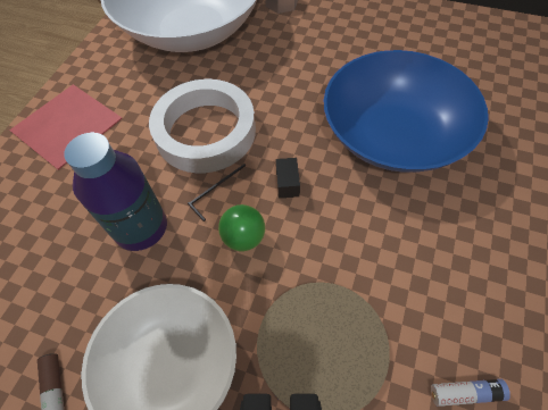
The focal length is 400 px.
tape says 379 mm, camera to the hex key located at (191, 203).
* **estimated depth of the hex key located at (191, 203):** 379 mm
